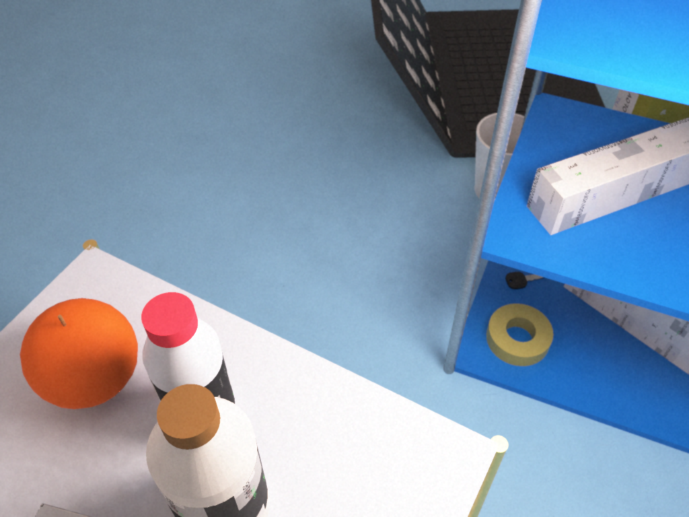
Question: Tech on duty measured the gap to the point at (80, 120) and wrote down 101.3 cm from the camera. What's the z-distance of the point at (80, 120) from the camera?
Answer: 101.3 cm

